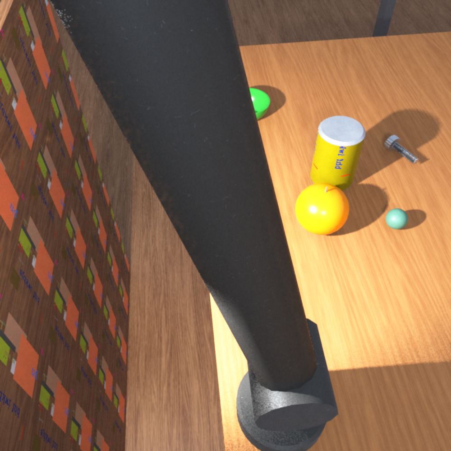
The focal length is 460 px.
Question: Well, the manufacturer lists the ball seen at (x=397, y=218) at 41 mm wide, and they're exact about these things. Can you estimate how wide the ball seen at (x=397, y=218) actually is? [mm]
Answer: 41 mm

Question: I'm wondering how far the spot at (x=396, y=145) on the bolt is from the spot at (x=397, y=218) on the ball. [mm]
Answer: 243 mm

